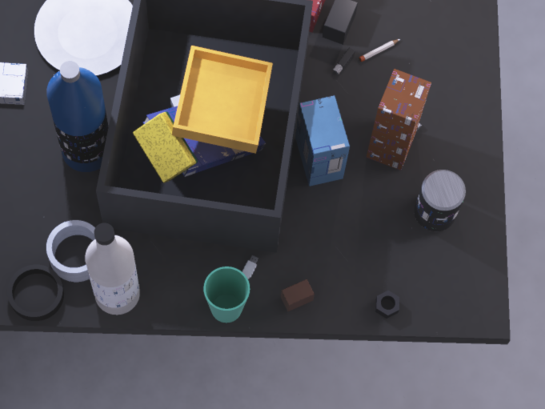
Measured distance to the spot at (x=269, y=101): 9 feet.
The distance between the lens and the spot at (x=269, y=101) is 9 feet.
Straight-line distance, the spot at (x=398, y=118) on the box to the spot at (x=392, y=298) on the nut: 1 foot.
